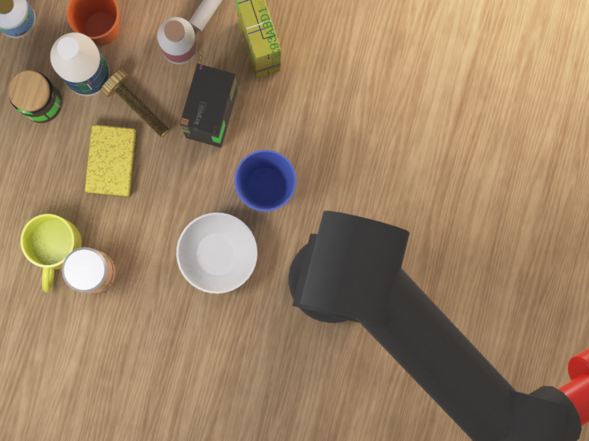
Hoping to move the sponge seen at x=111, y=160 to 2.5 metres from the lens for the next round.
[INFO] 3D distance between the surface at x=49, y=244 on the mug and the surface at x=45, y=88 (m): 0.25
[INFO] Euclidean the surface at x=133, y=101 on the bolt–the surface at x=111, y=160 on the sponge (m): 0.1
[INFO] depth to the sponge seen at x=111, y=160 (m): 2.17
